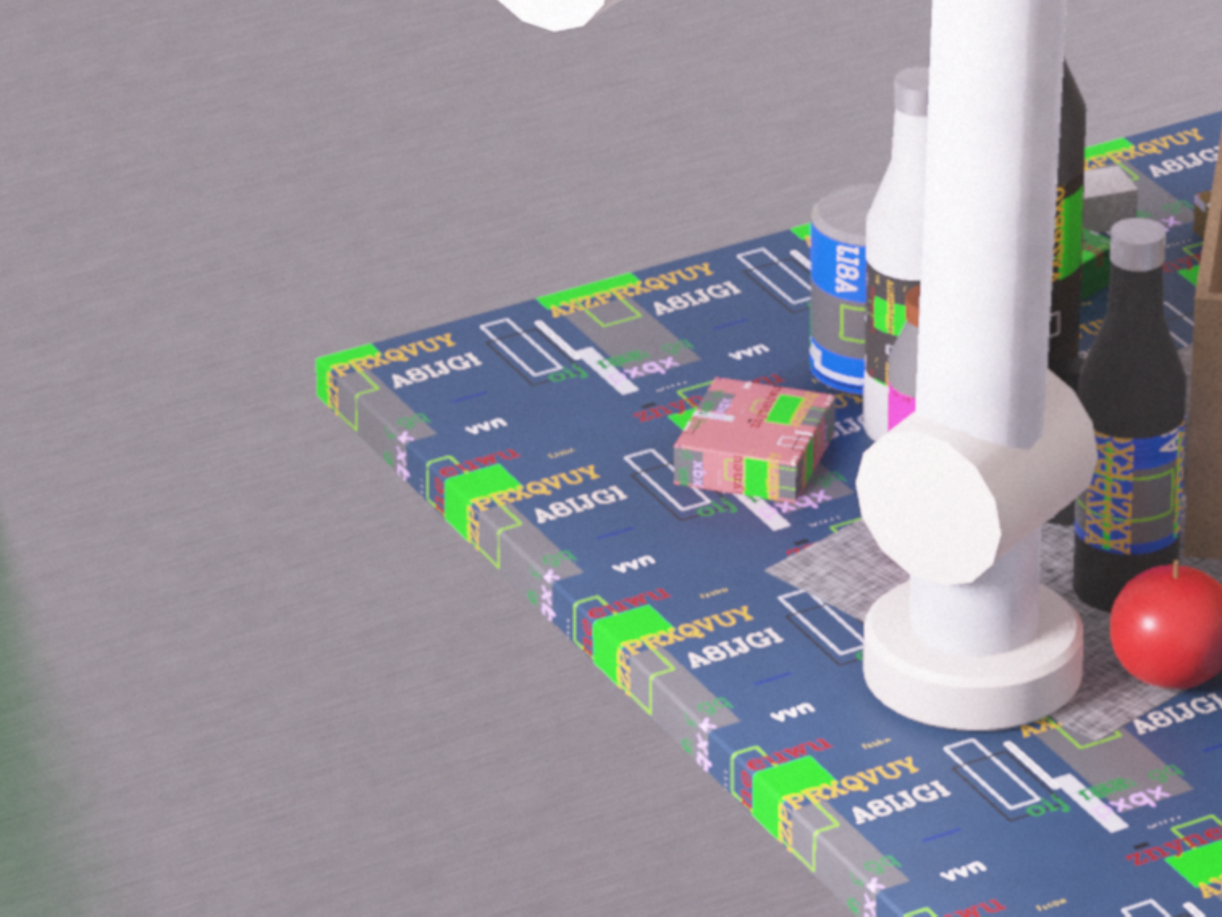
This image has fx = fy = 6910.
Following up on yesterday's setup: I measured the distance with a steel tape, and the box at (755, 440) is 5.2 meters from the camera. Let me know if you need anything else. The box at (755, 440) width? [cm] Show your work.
Distance = 520.0 cm (as stated)
Opposite edges: (683, 428), (822, 450)
Apparent size = √((822 − 683)² + (450 − 428)²) = 141 px
True size = distance × apparent size / focal length = 520.0 × 141 / 6910 = 10.6 cm
